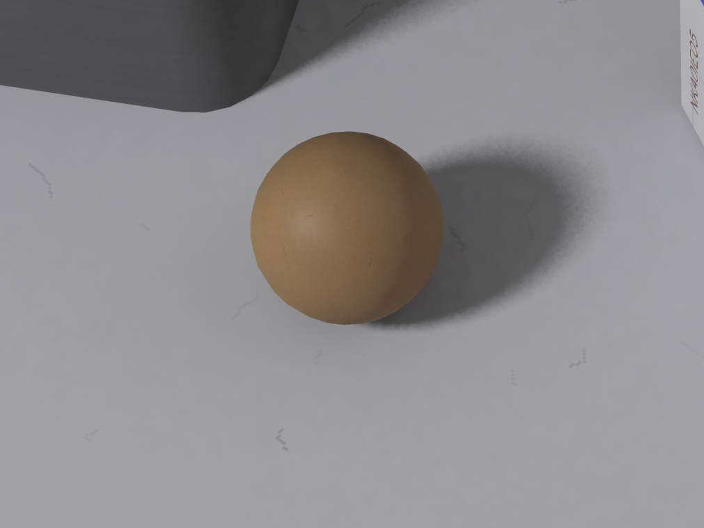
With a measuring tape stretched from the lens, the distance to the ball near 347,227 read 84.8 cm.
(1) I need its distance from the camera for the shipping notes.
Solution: 84.8 cm.
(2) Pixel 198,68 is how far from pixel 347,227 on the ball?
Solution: Roughly 9.1 cm.
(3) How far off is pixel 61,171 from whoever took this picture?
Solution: Roughly 92.4 cm.
